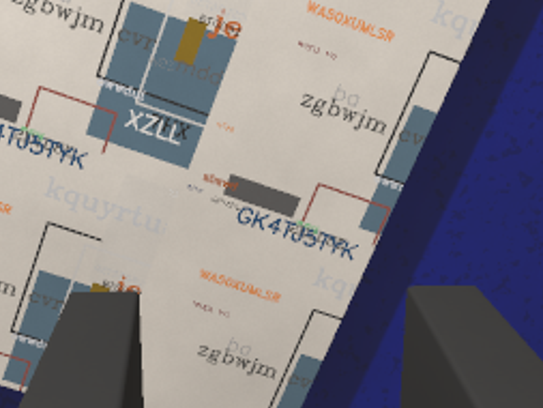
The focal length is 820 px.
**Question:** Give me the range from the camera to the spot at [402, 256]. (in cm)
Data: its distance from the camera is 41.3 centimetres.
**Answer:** 41.3

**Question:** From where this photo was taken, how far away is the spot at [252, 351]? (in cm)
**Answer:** 39.4

